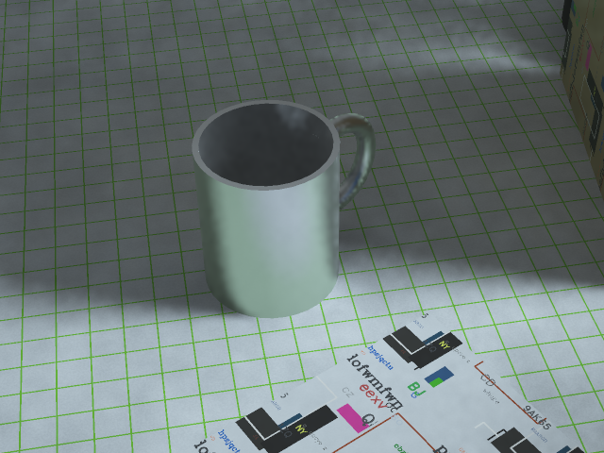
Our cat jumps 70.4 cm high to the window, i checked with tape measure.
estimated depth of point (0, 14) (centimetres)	74.2
